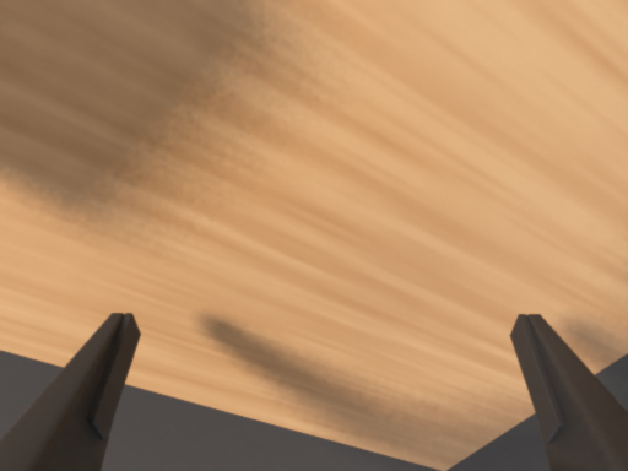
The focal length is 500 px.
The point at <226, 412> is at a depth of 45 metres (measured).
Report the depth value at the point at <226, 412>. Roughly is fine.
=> Roughly 0.17 metres. The 45 metres figure must have the wrong number or unit.
